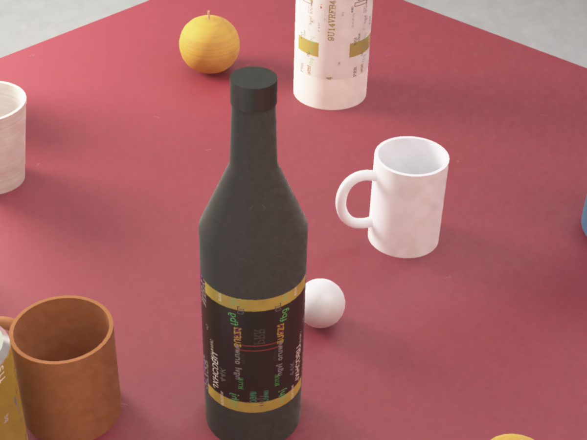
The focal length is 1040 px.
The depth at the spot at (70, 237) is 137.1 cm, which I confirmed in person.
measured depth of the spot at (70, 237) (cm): 137.1
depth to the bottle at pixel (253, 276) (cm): 94.8
